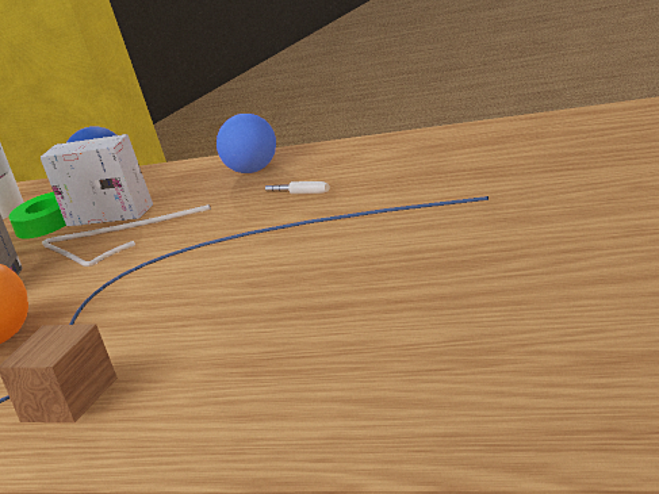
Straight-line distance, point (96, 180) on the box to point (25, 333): 214mm.
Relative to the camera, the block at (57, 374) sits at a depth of 1028mm.
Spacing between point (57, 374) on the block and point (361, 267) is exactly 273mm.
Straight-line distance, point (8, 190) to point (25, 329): 333mm.
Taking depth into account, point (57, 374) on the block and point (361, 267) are 273mm apart.
